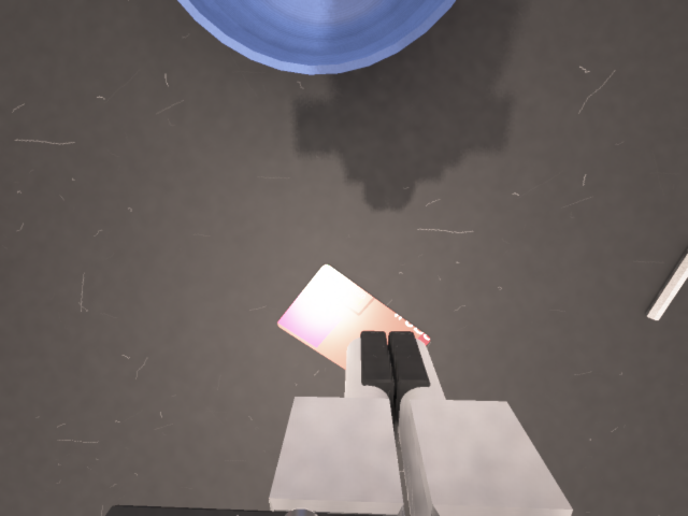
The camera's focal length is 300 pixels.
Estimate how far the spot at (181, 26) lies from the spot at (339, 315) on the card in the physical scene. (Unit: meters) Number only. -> 0.17
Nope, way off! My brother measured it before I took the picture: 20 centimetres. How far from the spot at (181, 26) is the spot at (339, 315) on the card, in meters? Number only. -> 0.2
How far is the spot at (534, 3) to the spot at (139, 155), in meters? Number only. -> 0.243
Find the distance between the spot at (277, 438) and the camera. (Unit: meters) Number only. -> 0.266
